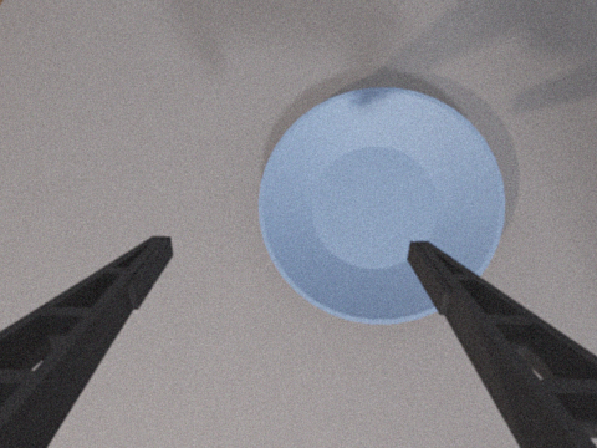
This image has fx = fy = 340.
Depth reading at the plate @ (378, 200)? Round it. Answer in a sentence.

The distance from the camera to the plate @ (378, 200) is 25cm.

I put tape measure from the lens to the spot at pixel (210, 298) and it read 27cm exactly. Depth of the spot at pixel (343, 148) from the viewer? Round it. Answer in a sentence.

The spot at pixel (343, 148) sits 26cm from the camera.

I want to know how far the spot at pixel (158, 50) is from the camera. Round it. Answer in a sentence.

Seen from the camera, the spot at pixel (158, 50) lies at a depth of 30cm.

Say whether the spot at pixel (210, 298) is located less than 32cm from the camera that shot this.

Yes

